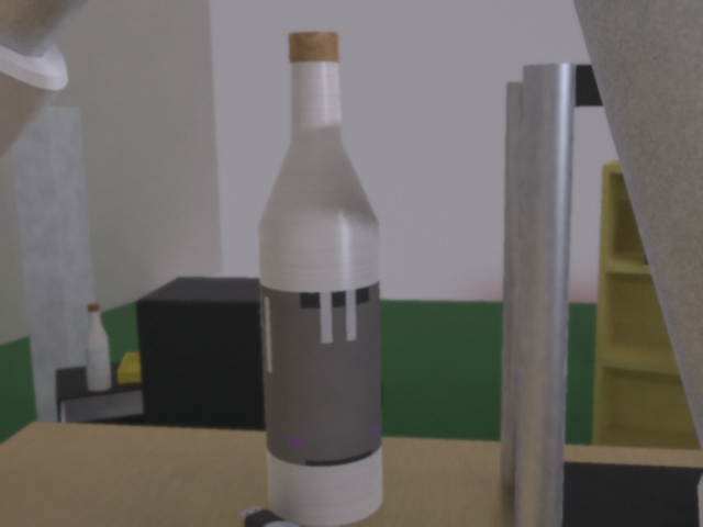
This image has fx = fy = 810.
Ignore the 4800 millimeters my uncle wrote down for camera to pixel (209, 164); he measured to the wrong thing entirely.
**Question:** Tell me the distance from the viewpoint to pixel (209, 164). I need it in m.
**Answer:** The range from the camera to pixel (209, 164) is 5.789 m.

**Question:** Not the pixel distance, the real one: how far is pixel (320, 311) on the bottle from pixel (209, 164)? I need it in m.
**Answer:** A straight line from pixel (320, 311) on the bottle to pixel (209, 164) would be 5.451 m long.

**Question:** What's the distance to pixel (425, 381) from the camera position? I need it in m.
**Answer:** Pixel (425, 381) is at a depth of 3.511 m.

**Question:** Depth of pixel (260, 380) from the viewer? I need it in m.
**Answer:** Along the camera's viewing axis, pixel (260, 380) is 1.592 m out.

